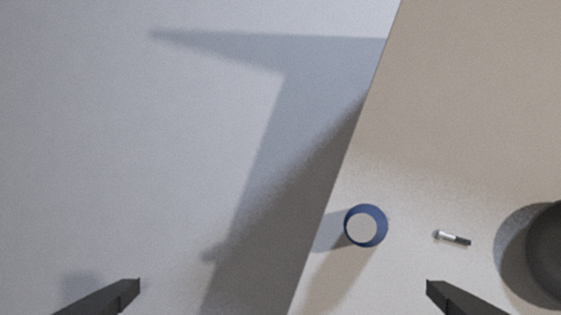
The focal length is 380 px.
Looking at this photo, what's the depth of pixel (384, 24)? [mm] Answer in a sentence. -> Seen from the camera, pixel (384, 24) lies at a depth of 1235 mm.
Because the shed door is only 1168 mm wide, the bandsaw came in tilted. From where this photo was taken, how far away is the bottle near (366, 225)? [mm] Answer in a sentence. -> Along the camera's viewing axis, the bottle near (366, 225) is 393 mm out.
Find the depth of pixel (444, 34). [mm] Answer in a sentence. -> The camera is separated from pixel (444, 34) by 549 mm.
